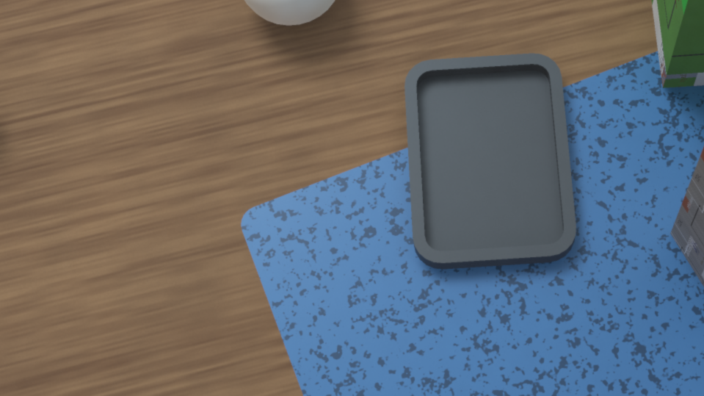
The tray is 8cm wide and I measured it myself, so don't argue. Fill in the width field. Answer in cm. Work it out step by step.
True size = 8.0 cm (given)
No estimate is needed, so the answer is 8.0 cm.
